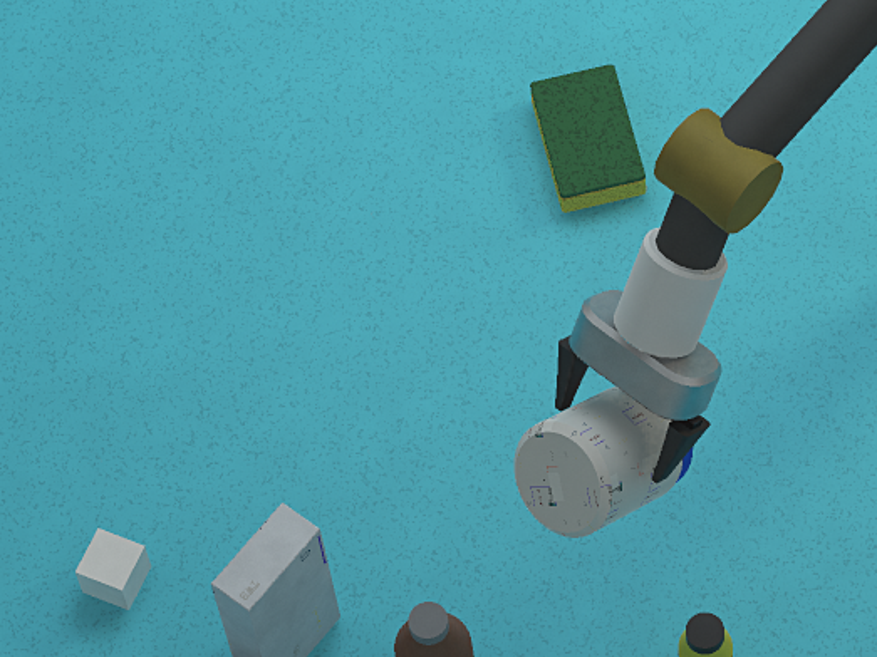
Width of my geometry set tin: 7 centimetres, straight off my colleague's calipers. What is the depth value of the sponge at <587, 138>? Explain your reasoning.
Real size ≈ 7.4 cm
Edge pixels: (546, 149), (632, 126)
Apparent size = √((632 − 546)² + (149 − 126)²) = 89 px
Focal length ≈ 4390 px
Distance from the camera = focal length × real size / apparent size = 4390 × 7.4 / 89 = 365.0 cm
